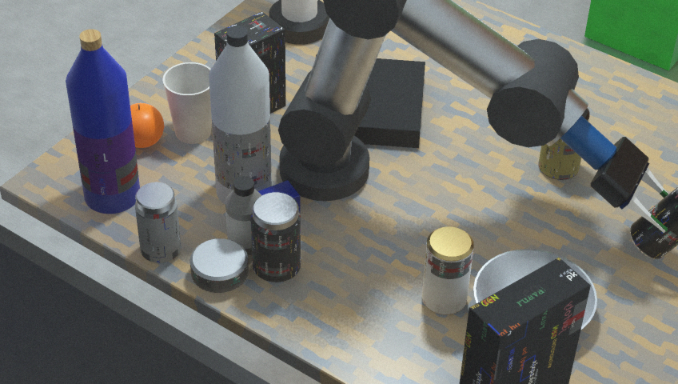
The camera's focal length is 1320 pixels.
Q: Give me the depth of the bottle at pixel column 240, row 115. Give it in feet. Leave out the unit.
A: 6.3
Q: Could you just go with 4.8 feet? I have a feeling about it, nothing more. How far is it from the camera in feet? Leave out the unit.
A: 6.3
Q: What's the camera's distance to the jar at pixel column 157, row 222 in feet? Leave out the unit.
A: 6.3
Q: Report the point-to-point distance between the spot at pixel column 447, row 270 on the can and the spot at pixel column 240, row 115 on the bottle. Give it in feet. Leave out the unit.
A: 1.2
